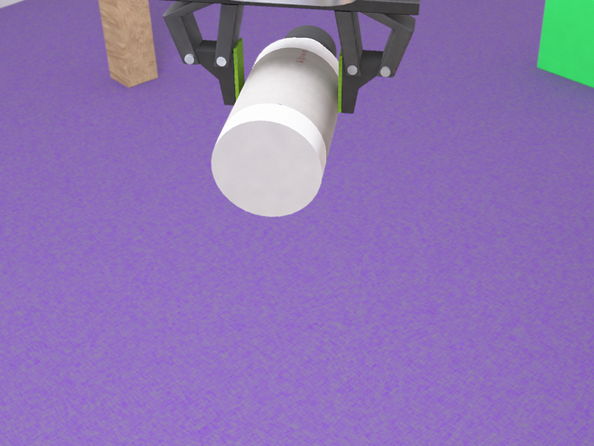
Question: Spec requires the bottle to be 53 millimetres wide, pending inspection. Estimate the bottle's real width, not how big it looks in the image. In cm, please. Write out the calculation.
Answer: Depth ≈ 37.2 cm
Edges: (238, 98), (331, 142)
Size in the image = √((331 - 238)² + (142 - 98)²) = 103 px
Focal length ≈ 860 px
True size = depth × size in the image / focal length = 37.2 × 103 / 860 = 4.5 cm
